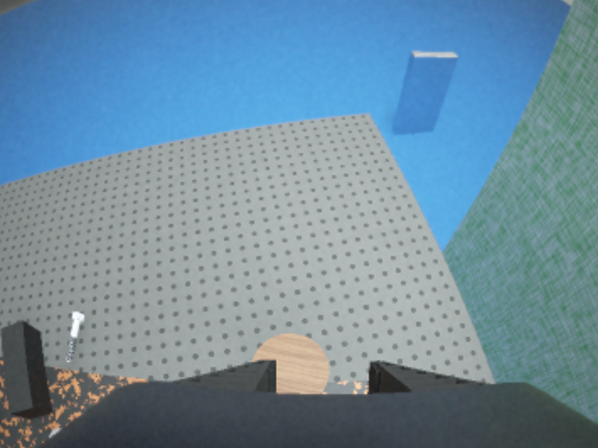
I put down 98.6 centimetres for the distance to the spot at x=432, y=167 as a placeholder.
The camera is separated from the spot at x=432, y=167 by 126.6 centimetres.
